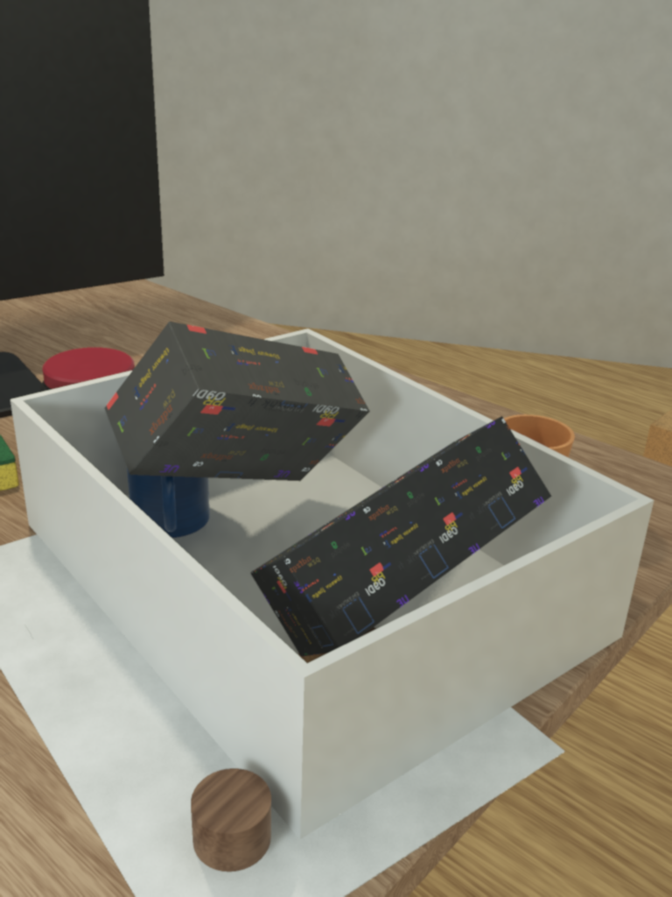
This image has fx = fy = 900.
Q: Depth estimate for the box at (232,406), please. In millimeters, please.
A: Around 643 mm.
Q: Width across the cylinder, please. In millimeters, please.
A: 42 mm
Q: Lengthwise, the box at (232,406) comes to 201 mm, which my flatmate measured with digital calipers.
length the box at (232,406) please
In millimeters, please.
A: The stated value is 201 mm.
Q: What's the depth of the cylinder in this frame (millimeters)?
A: The camera is 481 mm from the cylinder.
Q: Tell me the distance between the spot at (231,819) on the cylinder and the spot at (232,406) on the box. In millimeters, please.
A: I get 279 mm.
